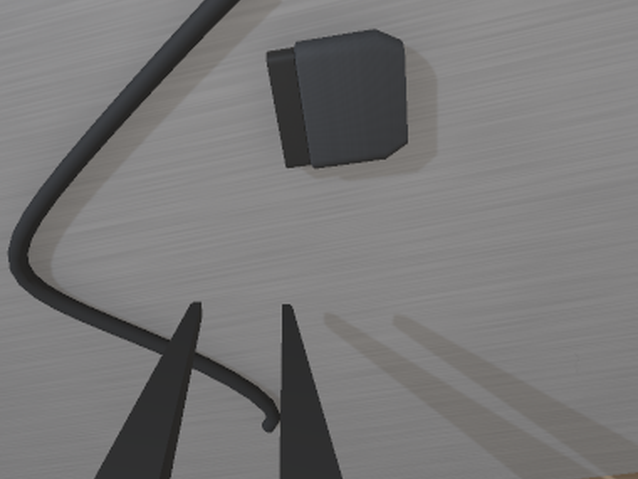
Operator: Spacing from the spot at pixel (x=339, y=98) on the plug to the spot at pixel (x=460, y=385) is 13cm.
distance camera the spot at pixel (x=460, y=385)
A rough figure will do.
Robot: The range from the camera to the spot at pixel (x=460, y=385) is 20cm.
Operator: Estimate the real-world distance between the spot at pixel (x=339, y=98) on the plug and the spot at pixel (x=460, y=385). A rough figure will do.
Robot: Between the spot at pixel (x=339, y=98) on the plug and the spot at pixel (x=460, y=385), the distance is 13cm.
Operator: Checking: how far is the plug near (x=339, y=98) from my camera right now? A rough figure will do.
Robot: The range from the camera to the plug near (x=339, y=98) is 12cm.
